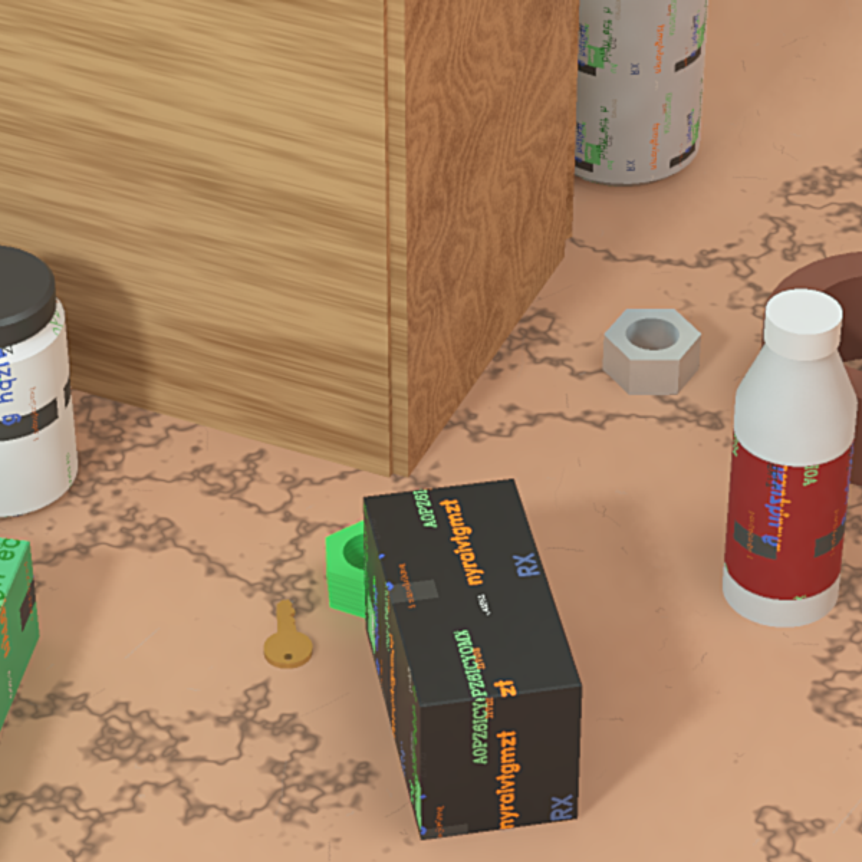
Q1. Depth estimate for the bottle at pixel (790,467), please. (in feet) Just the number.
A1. 4.3

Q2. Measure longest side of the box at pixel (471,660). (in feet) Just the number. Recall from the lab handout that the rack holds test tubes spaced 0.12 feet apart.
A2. 0.5

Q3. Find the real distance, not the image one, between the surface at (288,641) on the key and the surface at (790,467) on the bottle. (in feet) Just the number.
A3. 0.7

